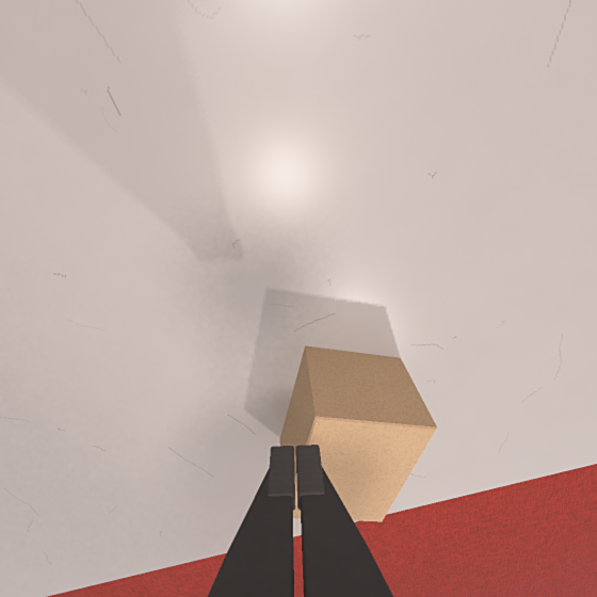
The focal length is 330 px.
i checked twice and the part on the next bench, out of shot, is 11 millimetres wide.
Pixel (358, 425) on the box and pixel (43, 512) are 266 millimetres apart.
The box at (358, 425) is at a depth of 154 millimetres.
